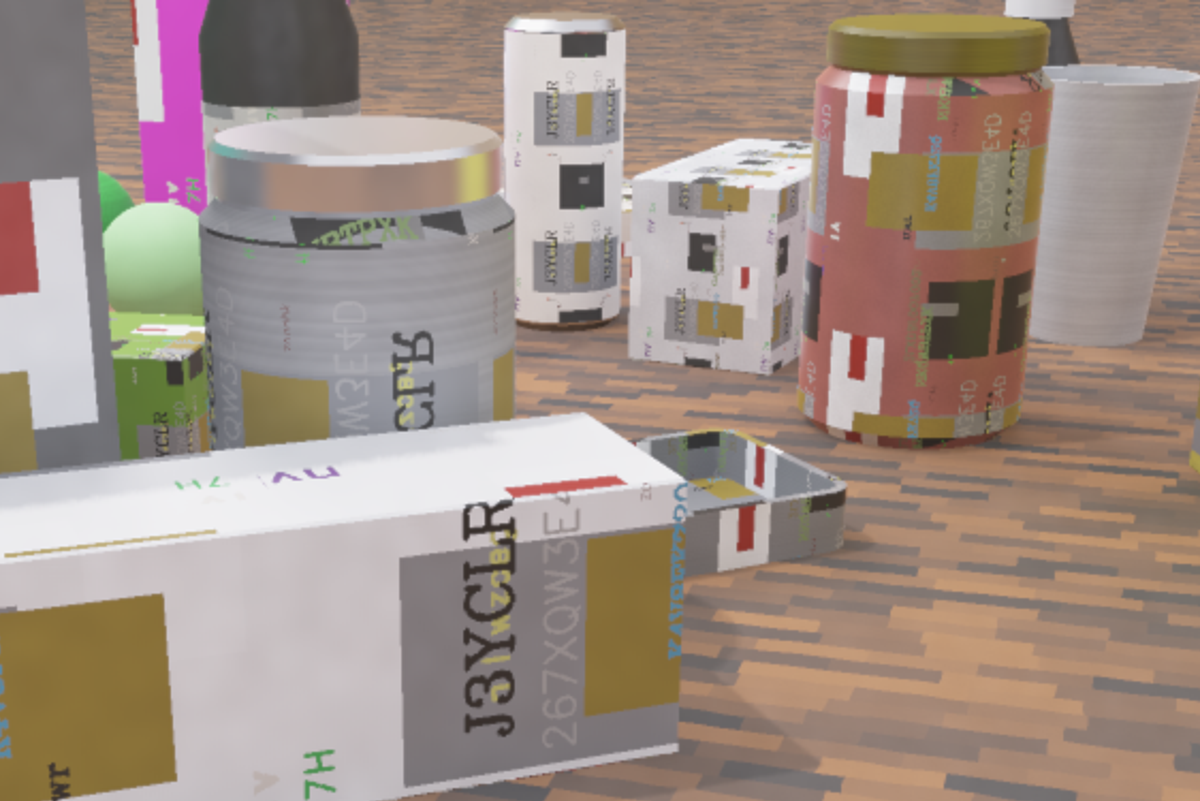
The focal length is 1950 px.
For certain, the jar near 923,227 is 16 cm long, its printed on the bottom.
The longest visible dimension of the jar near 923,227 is 16 cm.
